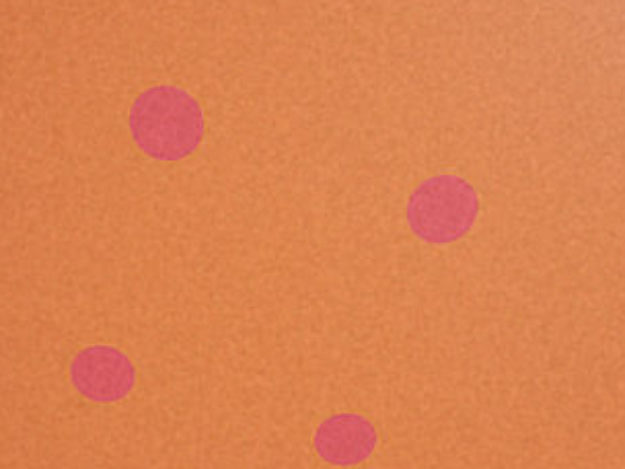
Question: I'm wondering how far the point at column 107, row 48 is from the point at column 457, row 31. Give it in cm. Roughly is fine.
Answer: ~4 cm

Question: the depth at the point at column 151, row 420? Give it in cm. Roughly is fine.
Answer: ~10 cm

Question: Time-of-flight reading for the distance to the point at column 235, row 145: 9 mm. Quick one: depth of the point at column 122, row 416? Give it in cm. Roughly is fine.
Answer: ~10 cm

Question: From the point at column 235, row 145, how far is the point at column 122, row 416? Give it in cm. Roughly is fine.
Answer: ~4 cm

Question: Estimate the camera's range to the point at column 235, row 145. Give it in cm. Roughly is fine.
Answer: 9 mm can't be right. It looks like about 9 cm.

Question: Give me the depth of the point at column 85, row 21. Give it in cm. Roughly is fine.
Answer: ~9 cm

